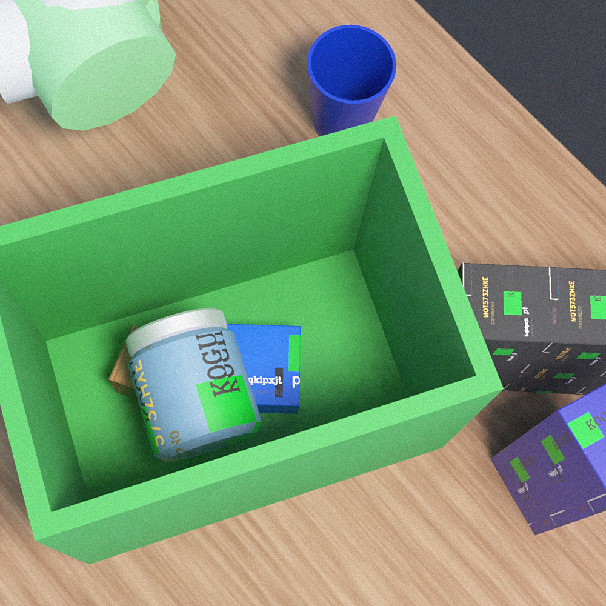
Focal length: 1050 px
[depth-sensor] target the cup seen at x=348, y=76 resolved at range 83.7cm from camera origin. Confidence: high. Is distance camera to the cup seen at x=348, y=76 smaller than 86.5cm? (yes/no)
yes
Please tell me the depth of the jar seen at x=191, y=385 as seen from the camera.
66.9cm
